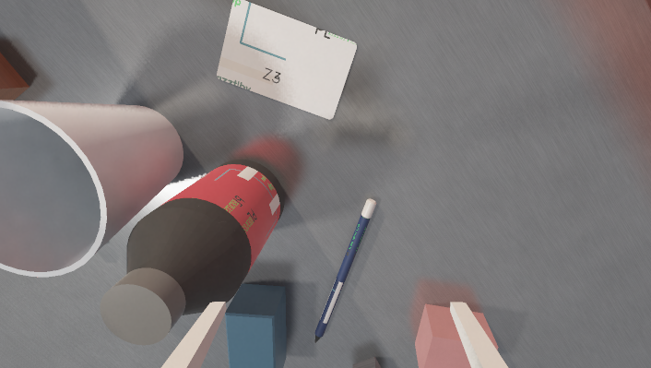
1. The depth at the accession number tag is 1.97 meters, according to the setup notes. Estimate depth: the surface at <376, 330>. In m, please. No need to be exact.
0.32 meters.
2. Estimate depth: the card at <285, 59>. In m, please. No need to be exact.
Estimated at 0.26 meters.
